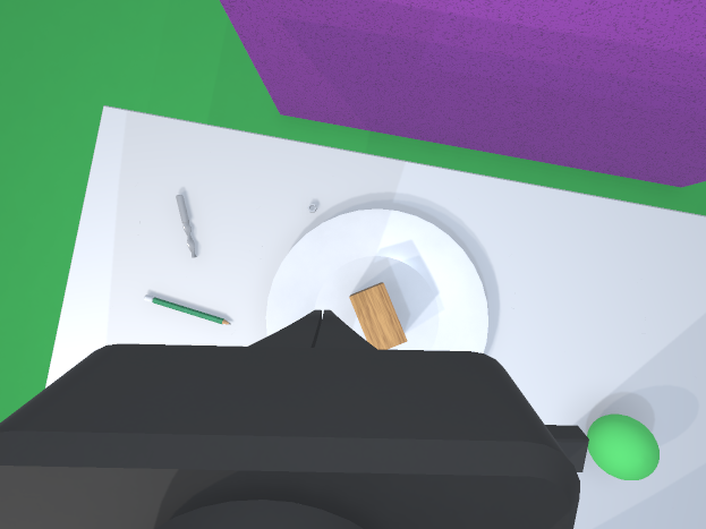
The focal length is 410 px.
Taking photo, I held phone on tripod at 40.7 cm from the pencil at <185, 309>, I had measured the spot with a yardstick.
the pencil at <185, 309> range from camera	40.7 cm
